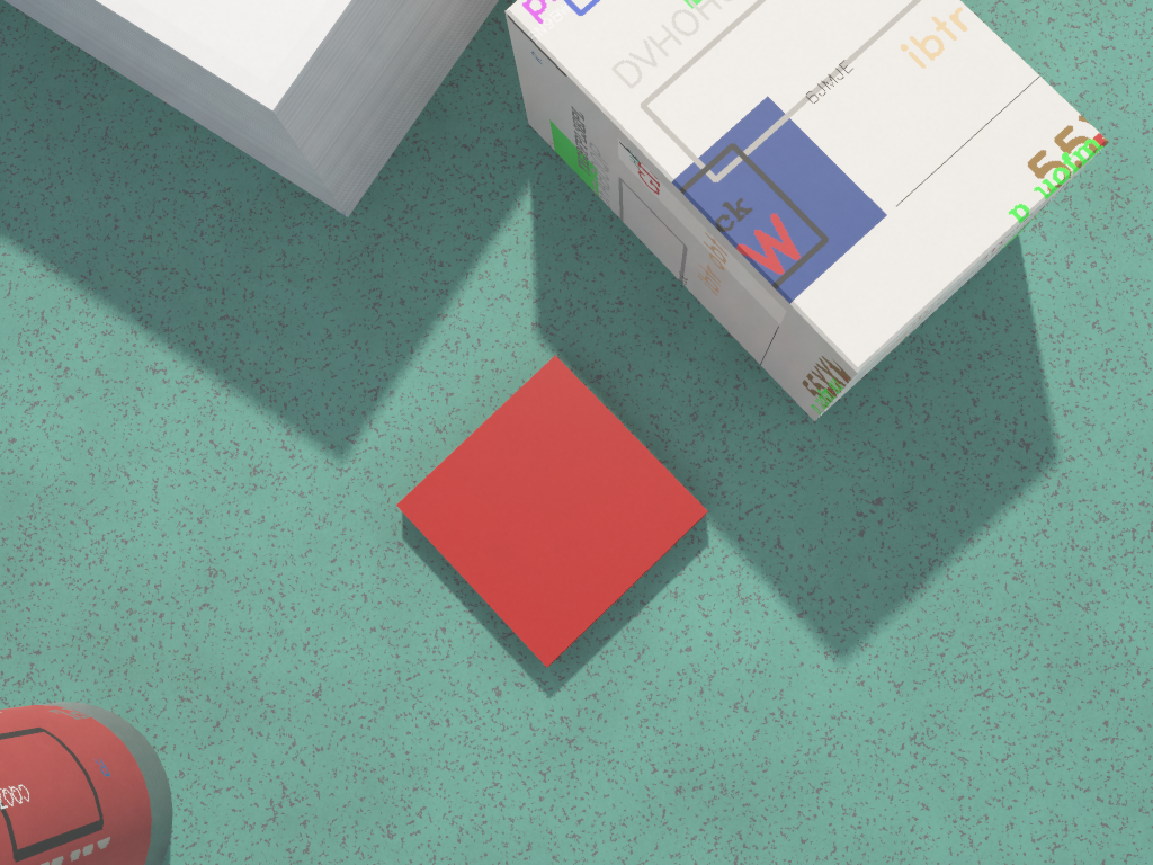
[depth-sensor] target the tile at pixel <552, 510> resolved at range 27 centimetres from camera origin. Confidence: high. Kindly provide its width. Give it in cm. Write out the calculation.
Depth = 27.0 cm (as stated)
Edge pixels: (472, 586), (631, 432)
Size in pixels = √((631 - 472)² + (586 - 432)²) = 221 px
Focal length ≈ 1250 px
True size = depth · size in pixels / focal length = 27.0 · 221 / 1250 = 4.8 cm
